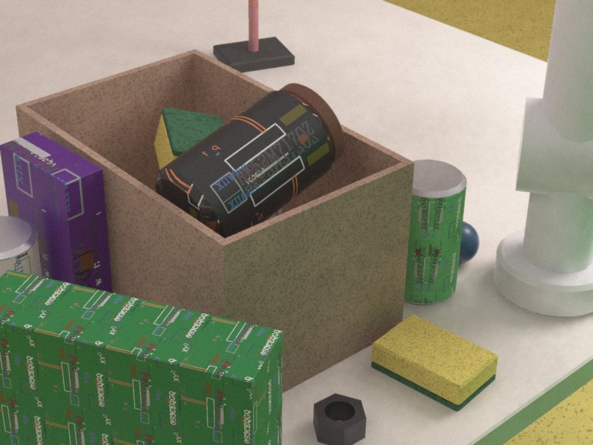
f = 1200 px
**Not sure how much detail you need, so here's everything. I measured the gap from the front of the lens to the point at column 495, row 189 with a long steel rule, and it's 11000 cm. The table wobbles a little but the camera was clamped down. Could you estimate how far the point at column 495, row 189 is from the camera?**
About 129.4 cm, going by the photo. Is 11000 cm a typo?

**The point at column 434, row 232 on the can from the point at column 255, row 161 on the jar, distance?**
20.8 cm

